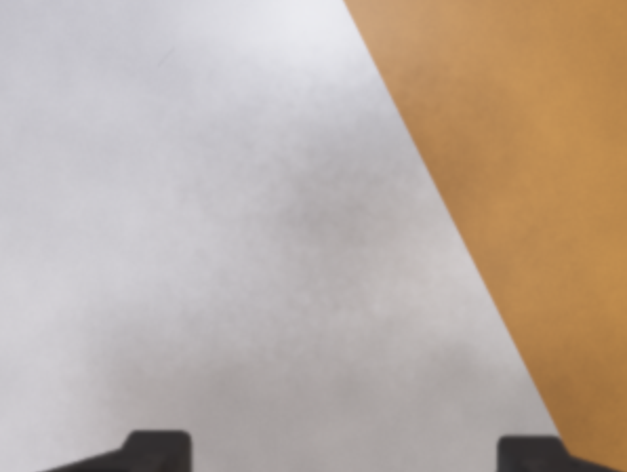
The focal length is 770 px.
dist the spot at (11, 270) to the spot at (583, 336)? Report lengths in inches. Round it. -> 7 in
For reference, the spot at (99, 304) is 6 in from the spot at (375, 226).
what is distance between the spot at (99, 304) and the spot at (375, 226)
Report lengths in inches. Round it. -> 6 in
